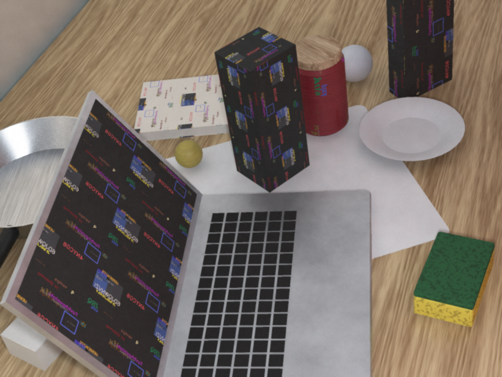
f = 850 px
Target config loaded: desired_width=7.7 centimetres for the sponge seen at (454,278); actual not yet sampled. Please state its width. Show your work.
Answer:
Distance from the camera ≈ 95.0 cm
Edge pixels: (423, 267), (484, 288)
Span in pixels = √((484 - 423)² + (288 - 267)²) = 65 px
Real span = distance from the camera · span in pixels / focal length = 95.0 · 65 / 850 = 7.3 cm
